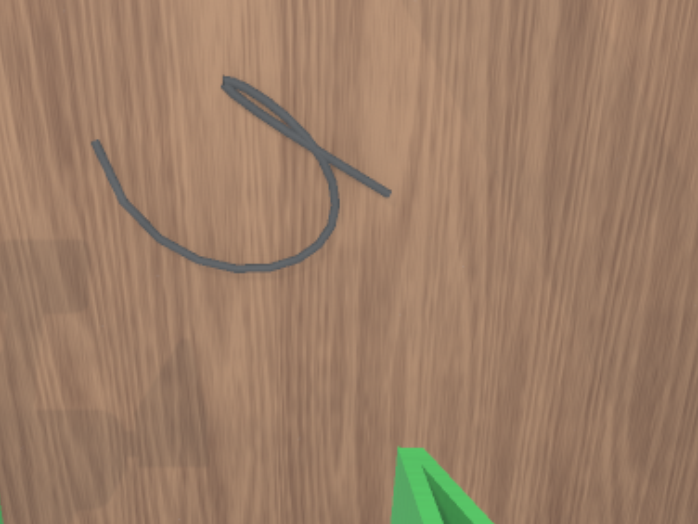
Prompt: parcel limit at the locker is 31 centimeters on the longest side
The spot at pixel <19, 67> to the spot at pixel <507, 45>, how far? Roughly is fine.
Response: 27 centimeters

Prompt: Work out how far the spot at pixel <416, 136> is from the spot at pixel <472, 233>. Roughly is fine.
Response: 7 centimeters

